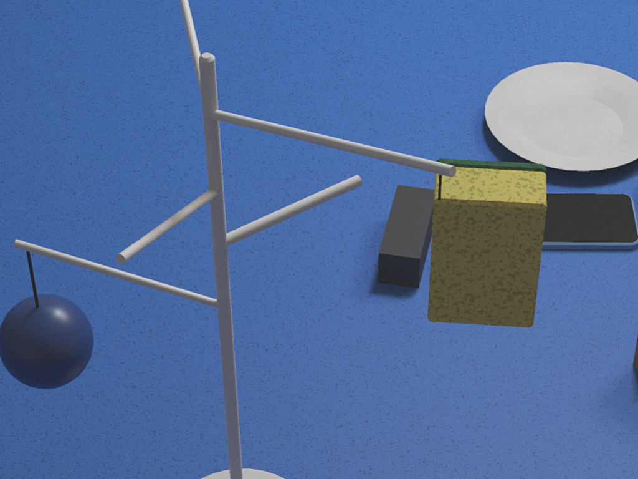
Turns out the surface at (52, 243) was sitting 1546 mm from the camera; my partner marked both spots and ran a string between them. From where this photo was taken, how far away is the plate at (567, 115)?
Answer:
1675 mm
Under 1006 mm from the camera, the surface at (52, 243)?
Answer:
no
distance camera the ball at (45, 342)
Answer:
1133 mm
